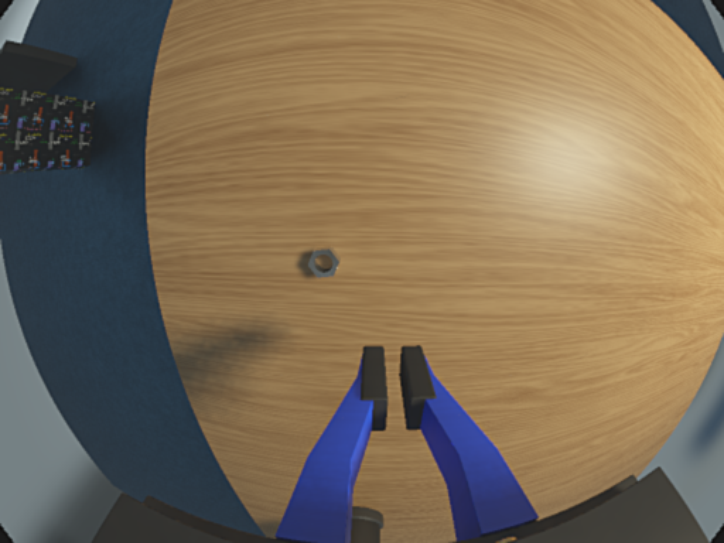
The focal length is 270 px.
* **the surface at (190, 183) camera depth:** 18 cm
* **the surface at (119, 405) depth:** 150 cm
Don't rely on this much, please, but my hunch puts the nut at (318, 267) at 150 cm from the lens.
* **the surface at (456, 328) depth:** 21 cm
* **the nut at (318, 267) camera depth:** 19 cm
